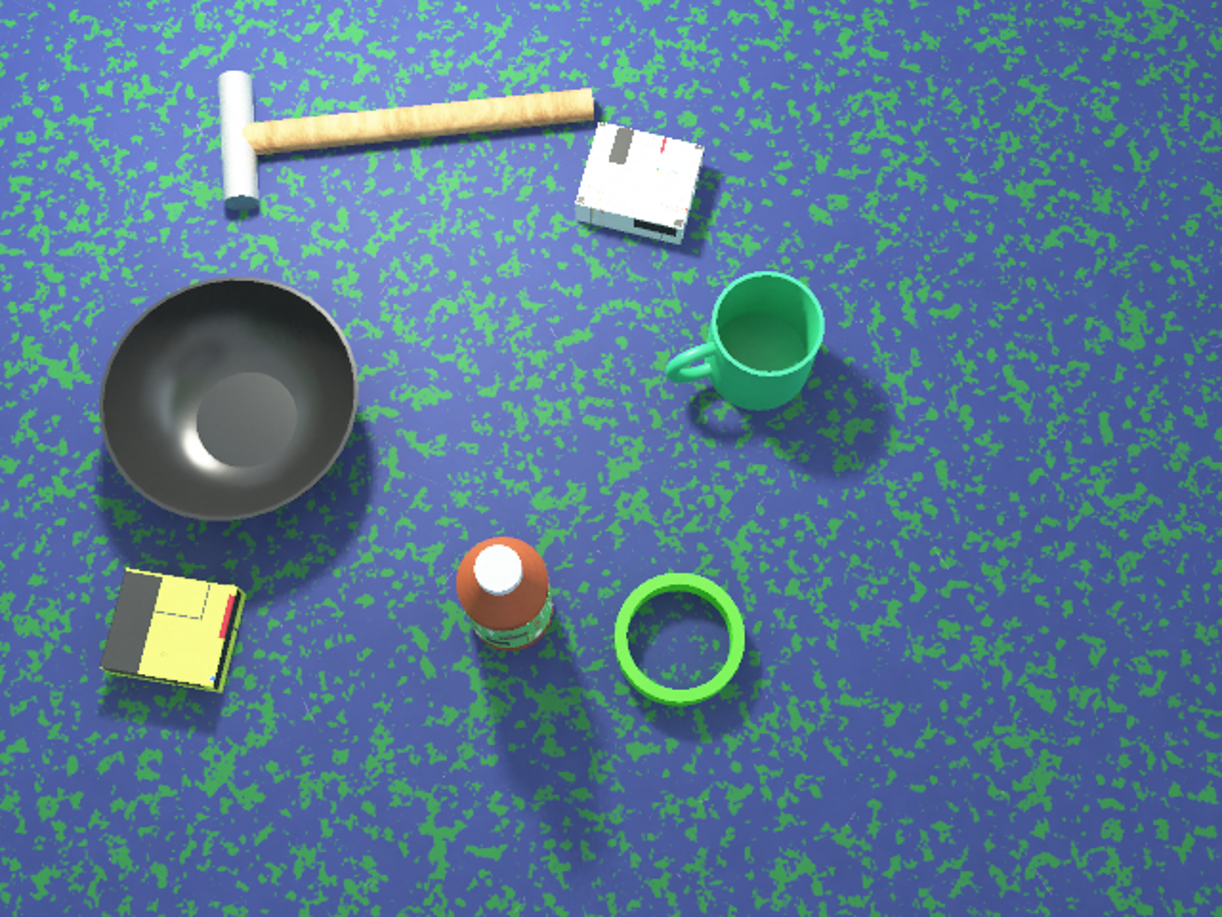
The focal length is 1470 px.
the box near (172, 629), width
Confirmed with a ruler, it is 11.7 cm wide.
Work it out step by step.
Actual size ~ 11.7 cm (as stated)
So the width is 11.7 cm.
